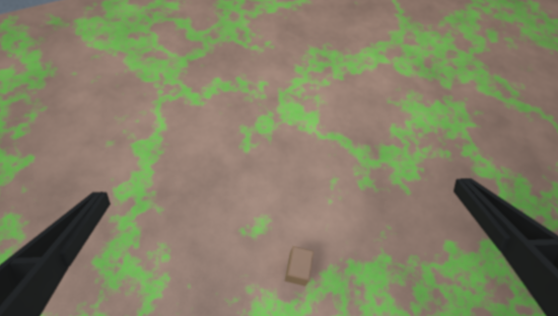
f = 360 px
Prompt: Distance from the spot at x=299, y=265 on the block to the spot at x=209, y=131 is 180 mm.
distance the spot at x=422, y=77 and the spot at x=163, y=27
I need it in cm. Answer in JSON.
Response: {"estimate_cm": 36.3}

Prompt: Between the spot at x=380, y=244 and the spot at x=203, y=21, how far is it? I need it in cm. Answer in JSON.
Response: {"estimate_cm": 37.8}

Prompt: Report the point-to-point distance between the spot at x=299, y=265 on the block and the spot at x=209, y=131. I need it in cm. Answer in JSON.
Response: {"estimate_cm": 18}

